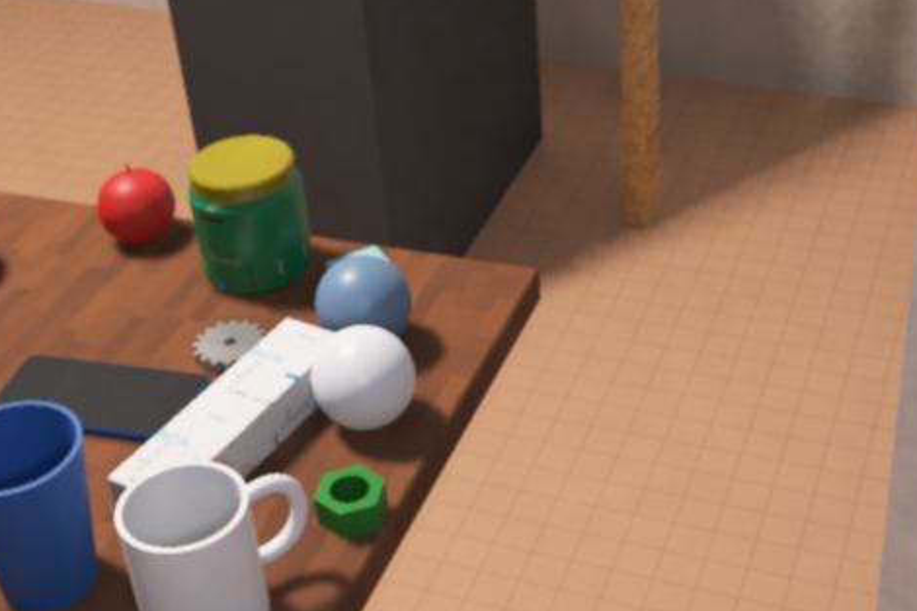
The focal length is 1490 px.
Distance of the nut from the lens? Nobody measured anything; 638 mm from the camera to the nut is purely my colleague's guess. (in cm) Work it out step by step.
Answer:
Real span ~ 4.2 cm
Opposite edges: (317, 510), (385, 493)
Apparent span = sqrt((385 - 317)**2 + (510 - 493)**2) = 70 px
Distance from the camera = focal length * real span / apparent span = 1490 * 4.2 / 70 = 89.4 cm
